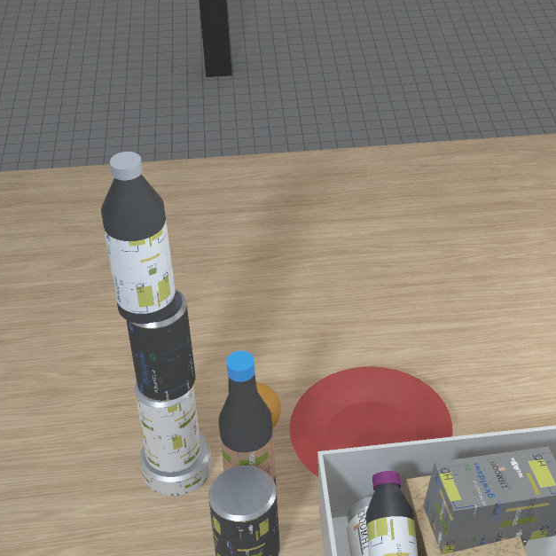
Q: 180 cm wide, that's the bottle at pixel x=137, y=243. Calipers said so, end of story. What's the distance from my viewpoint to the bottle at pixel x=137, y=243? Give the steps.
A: 180 cm can't be right, so I'll go by the picture.
Physical span: about 5.9 cm
Endpoints: (107, 241), (166, 233)
Apparent span = sqrt((166 - 107)^2 + (241 - 233)^2) = 60 px
Focal length: about 1110 px
Distance from the camera = focal length * physical span / apparent span = 1110 * 5.9 / 60 = 109.2 cm
